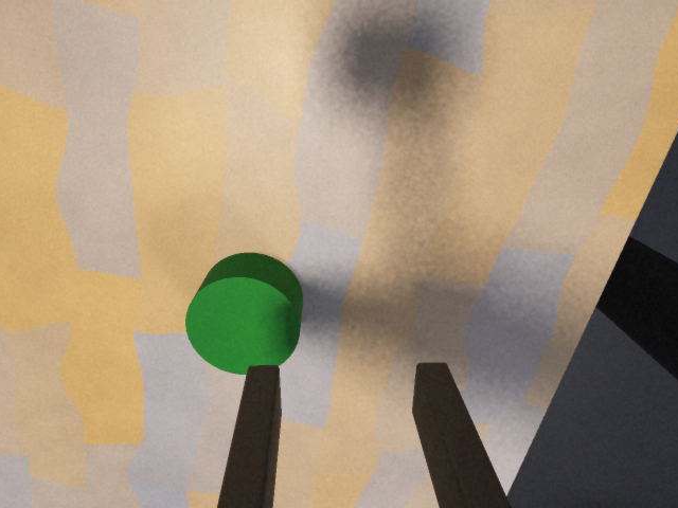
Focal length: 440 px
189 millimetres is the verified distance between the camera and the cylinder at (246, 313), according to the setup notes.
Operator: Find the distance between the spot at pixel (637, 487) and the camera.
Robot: The camera is 1258 millimetres from the spot at pixel (637, 487).
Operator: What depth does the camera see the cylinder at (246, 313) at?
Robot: 189 millimetres from the camera.
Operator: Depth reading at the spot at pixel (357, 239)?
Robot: It's 206 millimetres away.
